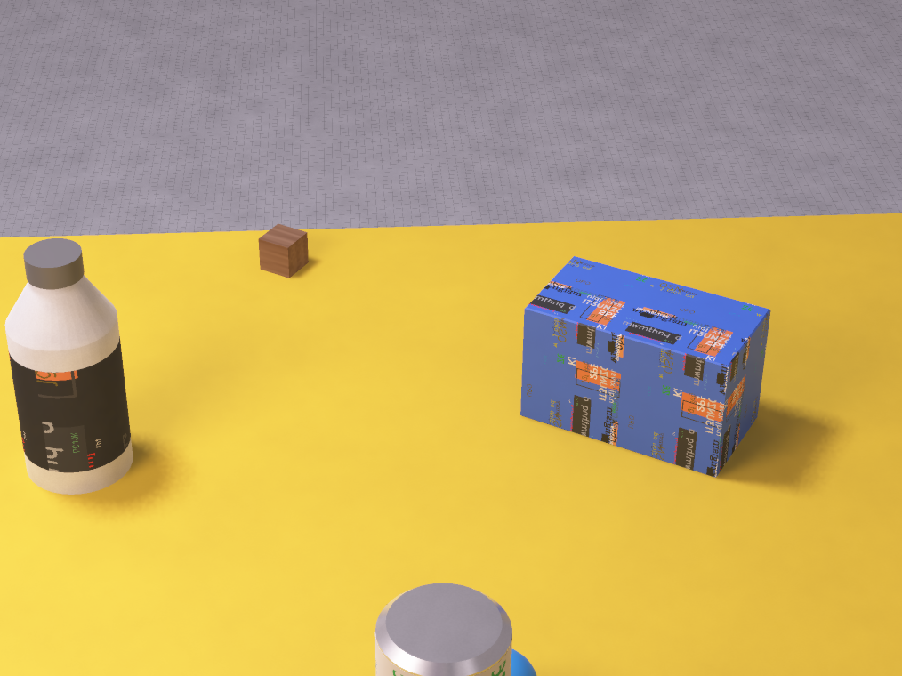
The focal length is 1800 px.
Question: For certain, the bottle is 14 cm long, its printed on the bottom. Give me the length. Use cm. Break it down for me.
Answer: Physical size ~ 14.0 cm, as given
So the length is 14.0 cm.
